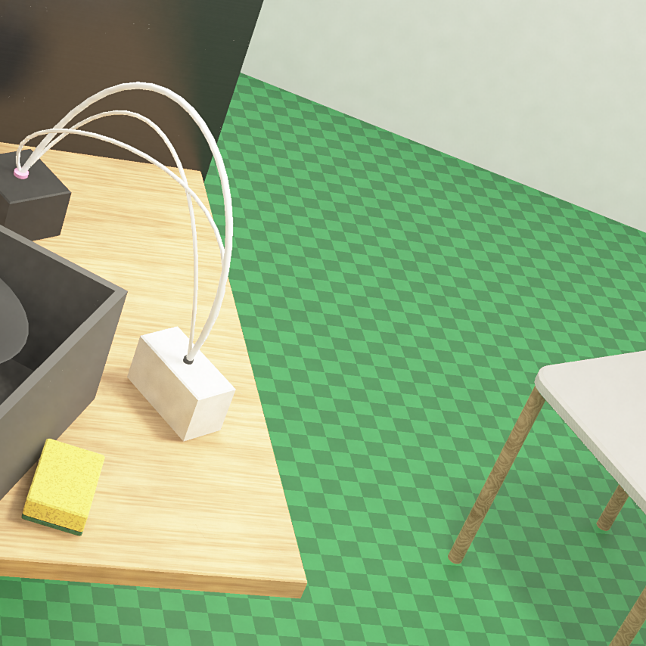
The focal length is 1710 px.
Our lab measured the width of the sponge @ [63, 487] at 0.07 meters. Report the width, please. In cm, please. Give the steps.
True span = 7.0 cm (your figure)
There's nothing to calculate: the width is 7.0 cm.
